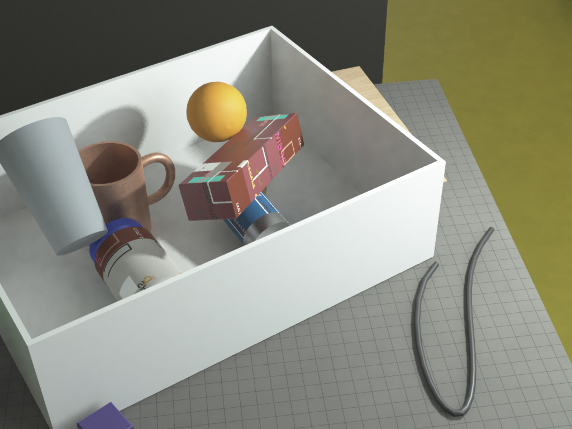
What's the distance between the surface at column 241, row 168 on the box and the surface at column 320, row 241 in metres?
about 0.099 metres

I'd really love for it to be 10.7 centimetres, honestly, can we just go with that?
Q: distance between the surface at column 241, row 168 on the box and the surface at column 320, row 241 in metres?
about 0.099 metres

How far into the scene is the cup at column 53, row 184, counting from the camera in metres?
about 0.801 metres

